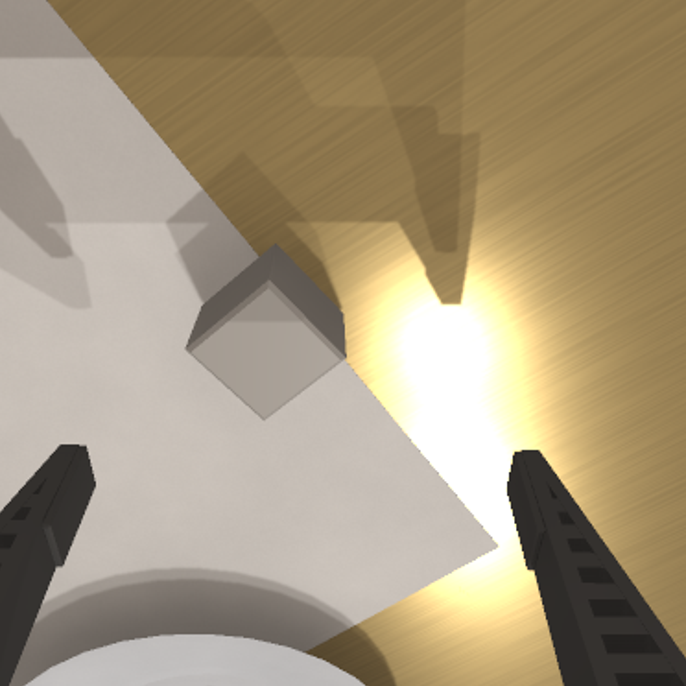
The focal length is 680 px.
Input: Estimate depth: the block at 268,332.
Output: 157 mm
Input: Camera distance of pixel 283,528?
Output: 220 mm
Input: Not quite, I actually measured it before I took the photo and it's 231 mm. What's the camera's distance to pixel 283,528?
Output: 231 mm
